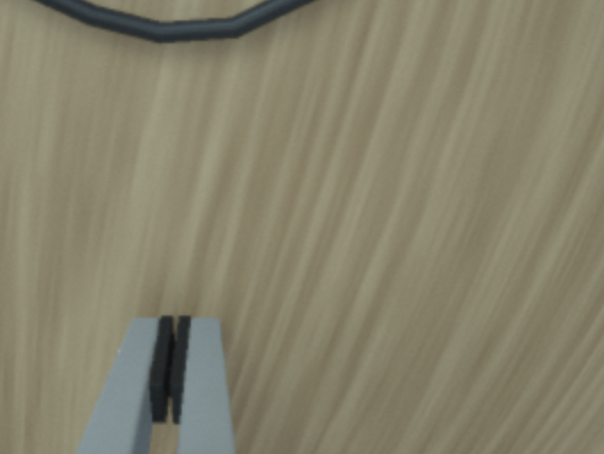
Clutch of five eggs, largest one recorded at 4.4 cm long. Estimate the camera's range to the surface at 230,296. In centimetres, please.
It's 11.6 cm away.

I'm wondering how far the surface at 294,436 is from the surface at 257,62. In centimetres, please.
Around 8.7 cm, point to point.

